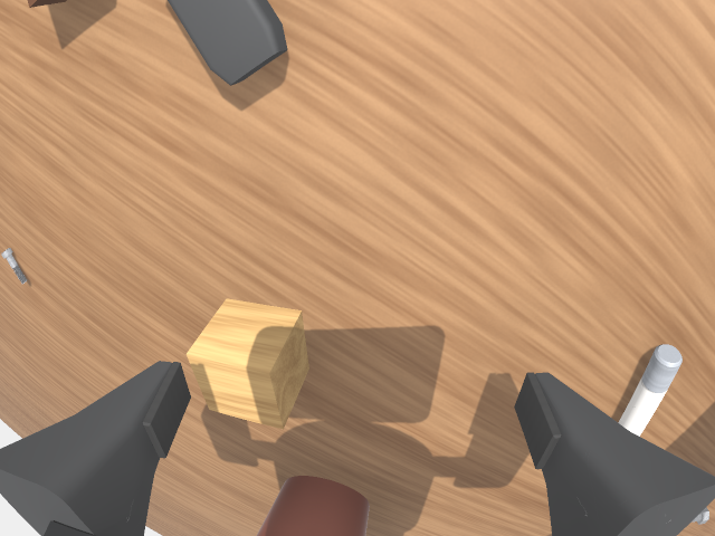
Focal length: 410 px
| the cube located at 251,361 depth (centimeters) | 11.1 |
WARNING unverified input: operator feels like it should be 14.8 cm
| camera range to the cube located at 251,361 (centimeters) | 11.1 |
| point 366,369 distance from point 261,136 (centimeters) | 8.3 |
